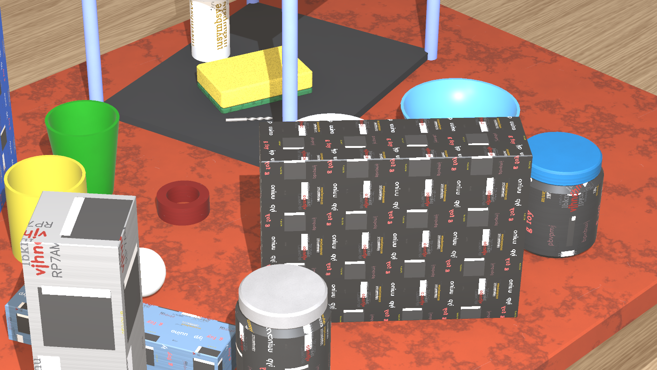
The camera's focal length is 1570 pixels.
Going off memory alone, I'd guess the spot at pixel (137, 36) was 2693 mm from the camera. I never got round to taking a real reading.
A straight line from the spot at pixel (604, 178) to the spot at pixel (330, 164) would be 402 mm long.
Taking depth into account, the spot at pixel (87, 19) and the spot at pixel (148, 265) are 345 mm apart.
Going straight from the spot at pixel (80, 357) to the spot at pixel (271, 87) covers 564 mm.
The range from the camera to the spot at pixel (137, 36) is 3653 mm.
